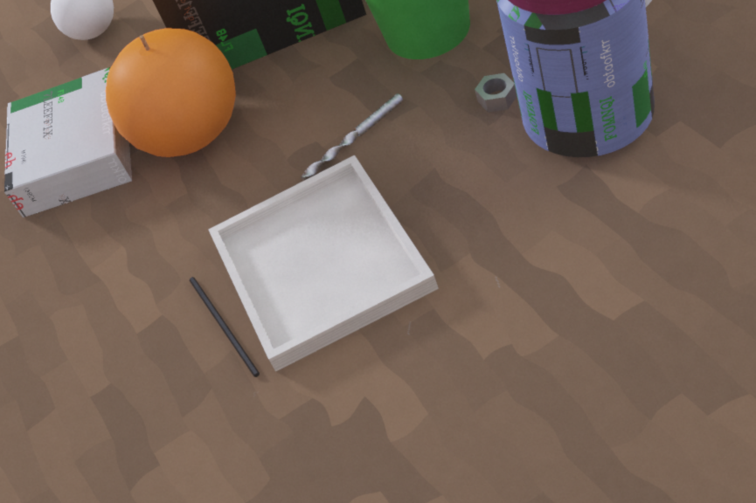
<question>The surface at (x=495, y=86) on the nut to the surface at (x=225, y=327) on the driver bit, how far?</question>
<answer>approximately 20.7 centimetres</answer>
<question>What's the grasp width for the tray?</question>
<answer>approximately 9.2 centimetres</answer>
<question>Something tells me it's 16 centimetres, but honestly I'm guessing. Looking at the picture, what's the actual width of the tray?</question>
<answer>approximately 9.2 centimetres</answer>
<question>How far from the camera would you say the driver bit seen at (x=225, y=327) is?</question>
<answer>approximately 58.3 centimetres</answer>
